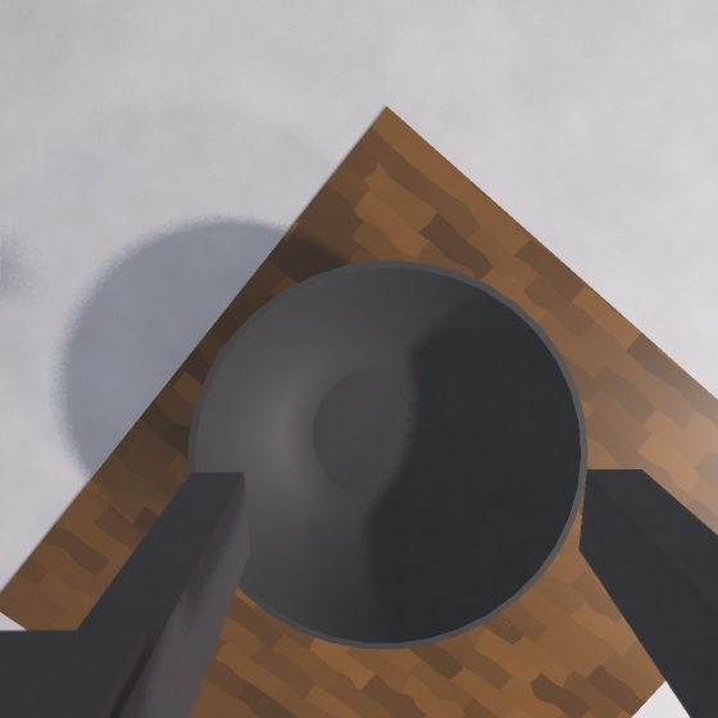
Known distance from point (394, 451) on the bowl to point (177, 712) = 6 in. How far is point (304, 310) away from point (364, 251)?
~1.6 in
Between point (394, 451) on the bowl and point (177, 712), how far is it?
6 in
